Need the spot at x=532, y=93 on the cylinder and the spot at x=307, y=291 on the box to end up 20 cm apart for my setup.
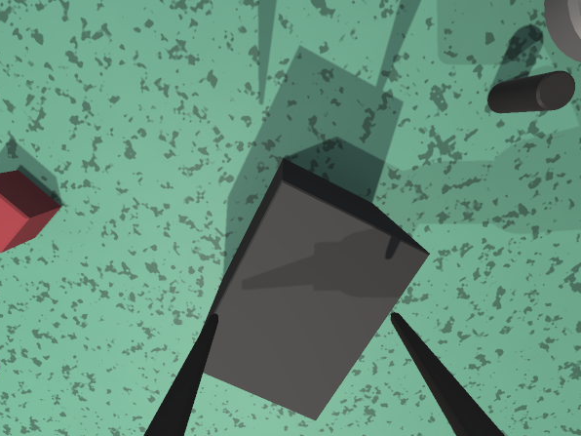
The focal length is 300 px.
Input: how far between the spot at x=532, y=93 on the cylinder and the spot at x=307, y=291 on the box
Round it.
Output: About 17 cm.
